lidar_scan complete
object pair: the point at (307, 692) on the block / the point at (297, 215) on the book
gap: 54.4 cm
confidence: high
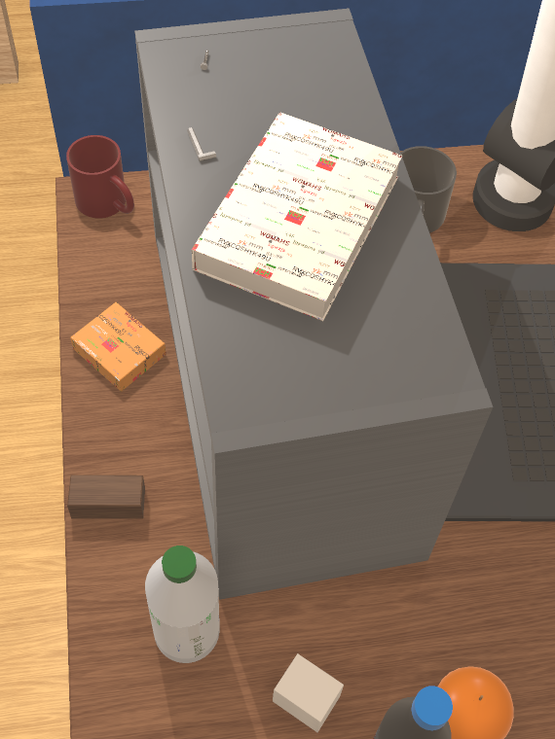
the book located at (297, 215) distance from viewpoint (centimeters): 107.8
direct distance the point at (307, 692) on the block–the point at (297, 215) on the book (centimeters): 54.4
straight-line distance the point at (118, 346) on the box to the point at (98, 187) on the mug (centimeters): 26.4
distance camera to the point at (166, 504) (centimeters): 137.9
